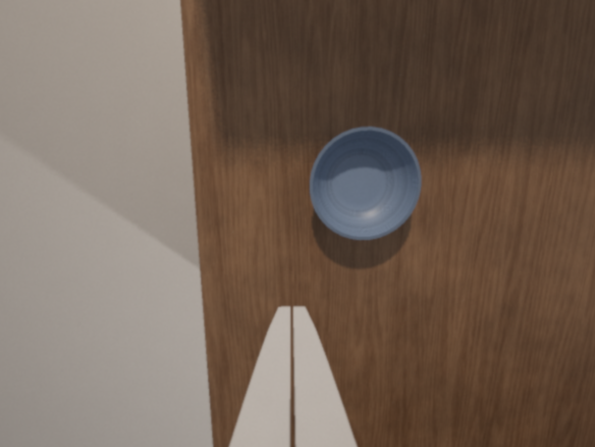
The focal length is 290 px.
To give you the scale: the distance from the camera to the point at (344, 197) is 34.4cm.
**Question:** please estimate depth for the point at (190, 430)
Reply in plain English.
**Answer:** That's 158.9cm.

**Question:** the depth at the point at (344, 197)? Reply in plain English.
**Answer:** You said it's 34.4cm.

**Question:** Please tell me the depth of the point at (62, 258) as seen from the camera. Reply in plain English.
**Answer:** The depth is 135.8cm.

